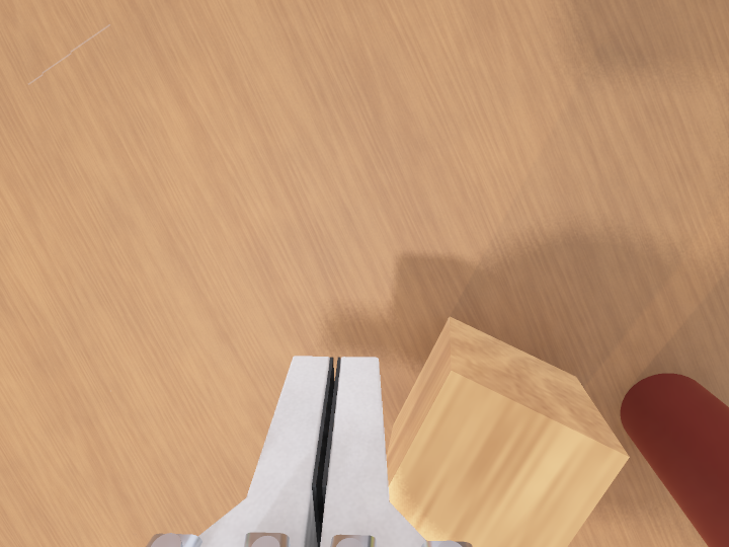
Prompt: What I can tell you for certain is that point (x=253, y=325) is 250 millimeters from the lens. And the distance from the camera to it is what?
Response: 250 millimeters

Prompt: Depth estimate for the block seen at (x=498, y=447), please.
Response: 167 millimeters

